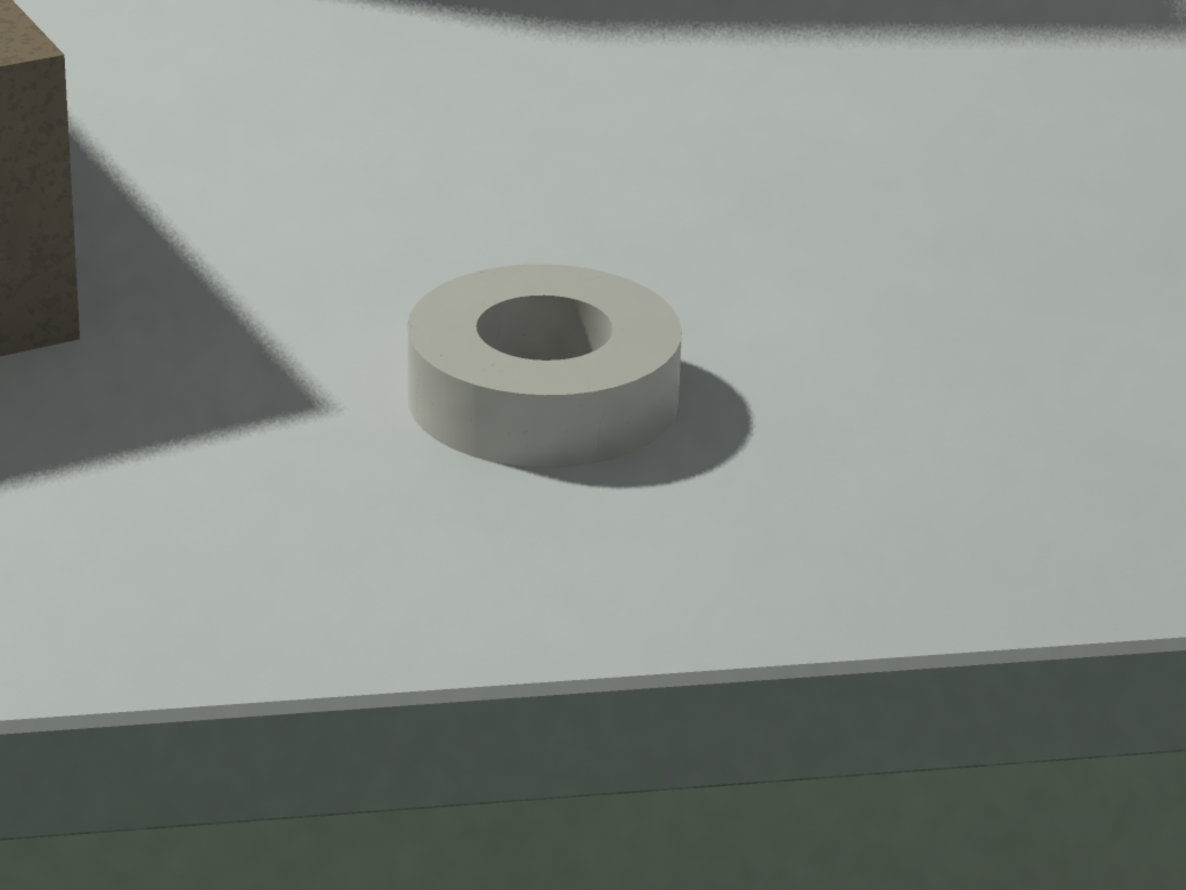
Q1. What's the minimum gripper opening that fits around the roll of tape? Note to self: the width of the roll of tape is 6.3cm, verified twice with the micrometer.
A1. 6.3cm.

